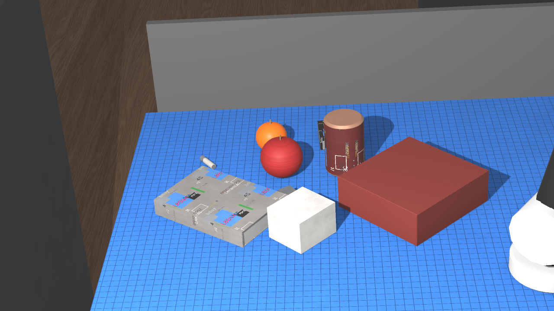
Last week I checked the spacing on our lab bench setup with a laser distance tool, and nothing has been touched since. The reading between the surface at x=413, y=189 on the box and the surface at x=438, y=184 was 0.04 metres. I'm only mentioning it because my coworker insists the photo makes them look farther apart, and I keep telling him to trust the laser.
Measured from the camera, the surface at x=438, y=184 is 1.57 metres away.
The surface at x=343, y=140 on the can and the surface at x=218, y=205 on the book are 0.22 metres apart.
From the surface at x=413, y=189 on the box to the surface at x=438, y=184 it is 0.04 metres.
